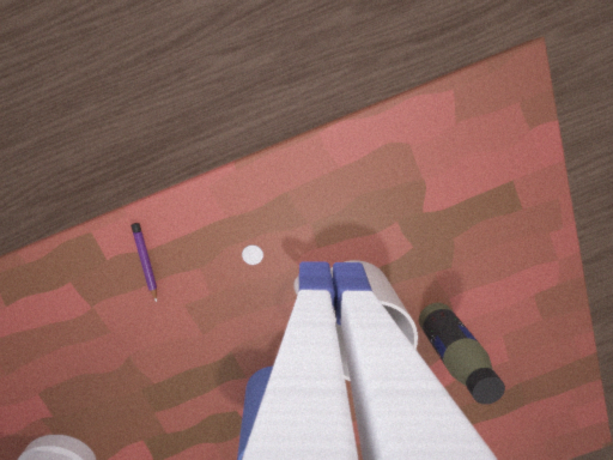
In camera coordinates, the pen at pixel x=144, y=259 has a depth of 40.7 centimeters.
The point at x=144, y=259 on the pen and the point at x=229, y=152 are 71.8 centimeters apart.
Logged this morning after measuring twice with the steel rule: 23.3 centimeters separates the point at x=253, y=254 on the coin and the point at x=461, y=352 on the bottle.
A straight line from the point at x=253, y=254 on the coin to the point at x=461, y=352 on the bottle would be 23.3 centimeters long.
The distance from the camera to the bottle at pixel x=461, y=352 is 37 centimeters.
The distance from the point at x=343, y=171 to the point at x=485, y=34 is 89.4 centimeters.
